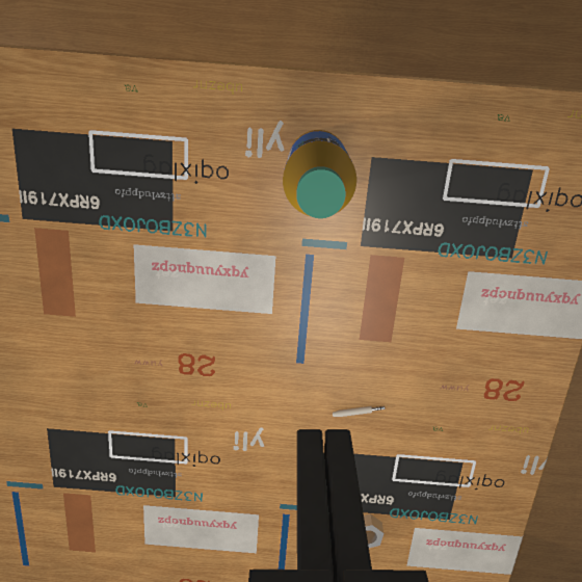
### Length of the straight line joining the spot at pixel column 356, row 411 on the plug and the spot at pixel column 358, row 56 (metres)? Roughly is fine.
approximately 0.98 m

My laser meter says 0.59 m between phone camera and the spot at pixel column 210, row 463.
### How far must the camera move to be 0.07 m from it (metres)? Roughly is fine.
0.52 m

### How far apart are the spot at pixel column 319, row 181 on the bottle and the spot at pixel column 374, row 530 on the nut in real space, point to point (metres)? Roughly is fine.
approximately 0.44 m

